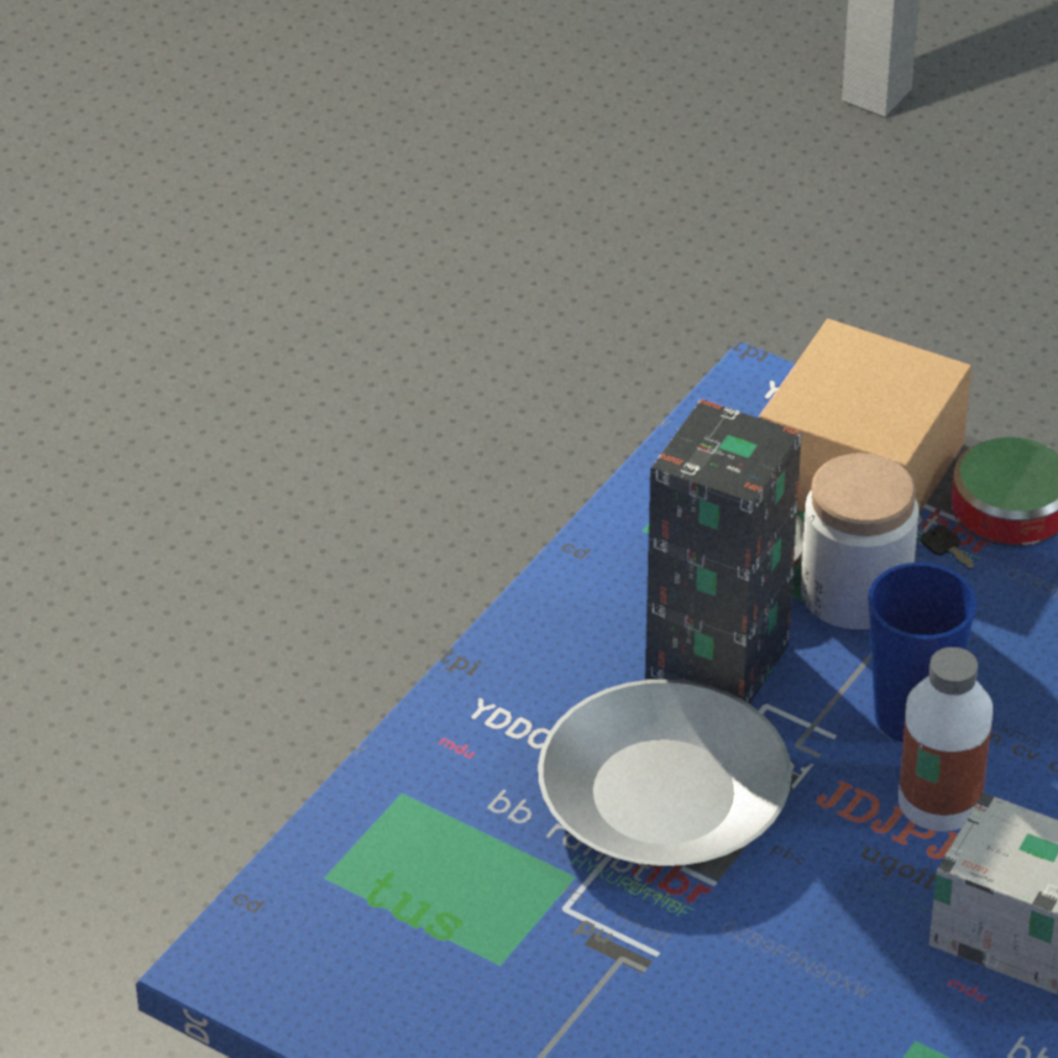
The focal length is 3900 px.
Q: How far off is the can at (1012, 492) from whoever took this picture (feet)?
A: 9 ft
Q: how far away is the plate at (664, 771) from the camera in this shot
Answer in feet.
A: 8 ft
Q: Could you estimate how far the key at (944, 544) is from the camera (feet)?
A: 9 ft
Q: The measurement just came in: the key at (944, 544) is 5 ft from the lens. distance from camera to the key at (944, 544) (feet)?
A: 5 ft
